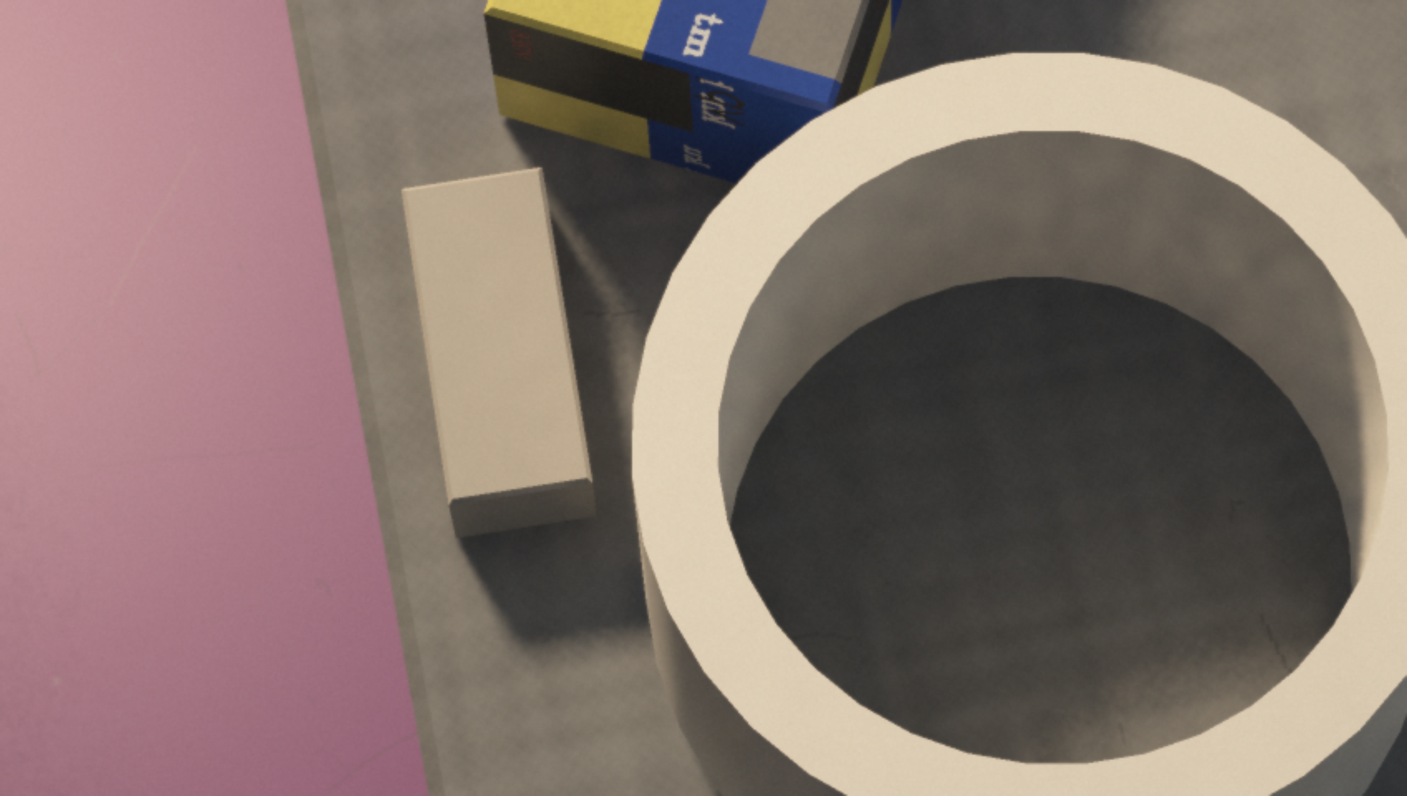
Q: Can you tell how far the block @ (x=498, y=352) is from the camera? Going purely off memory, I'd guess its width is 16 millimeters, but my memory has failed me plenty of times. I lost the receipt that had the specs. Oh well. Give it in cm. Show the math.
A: Physical span ≈ 1.7 cm
Endpoints: (428, 363), (569, 341)
Span in the image = √((569 − 428)² + (363 − 341)²) = 143 px
Focal length ≈ 5510 px
Depth = focal length × physical span / span in the image = 5510 × 1.7 / 143 = 65.5 cm
